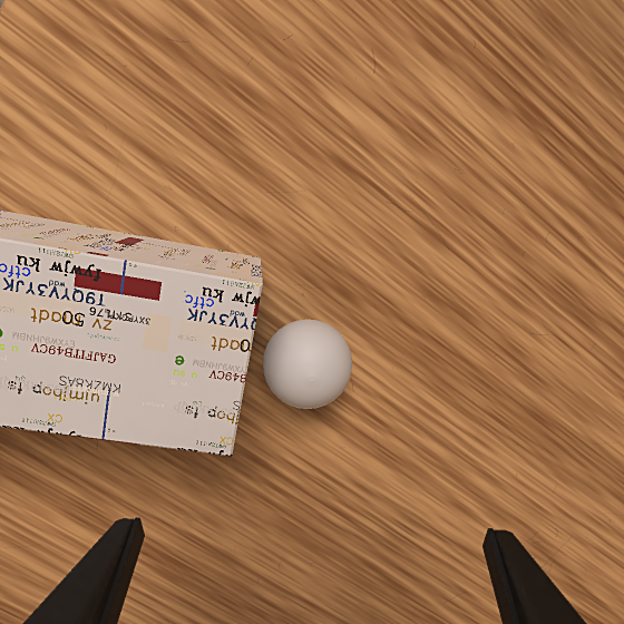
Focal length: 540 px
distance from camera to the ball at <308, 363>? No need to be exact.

0.22 m

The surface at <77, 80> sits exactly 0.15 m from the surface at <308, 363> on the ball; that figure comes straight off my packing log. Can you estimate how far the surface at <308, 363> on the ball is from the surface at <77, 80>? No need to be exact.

0.15 m

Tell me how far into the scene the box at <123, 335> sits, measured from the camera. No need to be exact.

0.17 m

